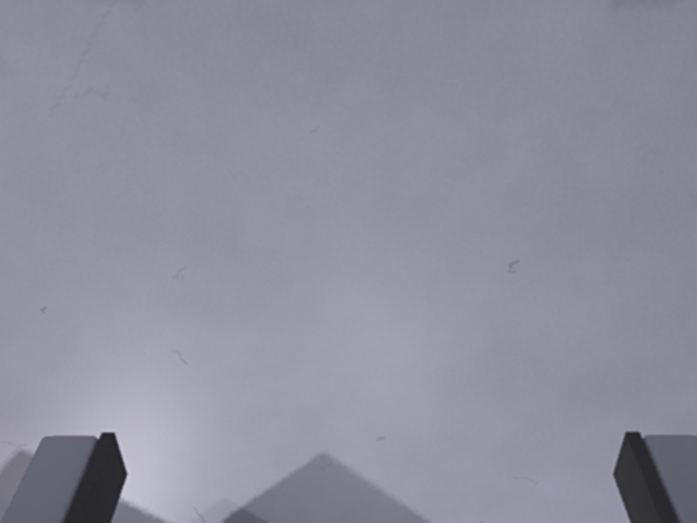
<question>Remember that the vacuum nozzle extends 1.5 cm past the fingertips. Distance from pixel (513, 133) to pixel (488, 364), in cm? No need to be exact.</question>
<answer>7 cm.</answer>
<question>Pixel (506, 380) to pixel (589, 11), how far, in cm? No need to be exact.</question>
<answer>10 cm.</answer>
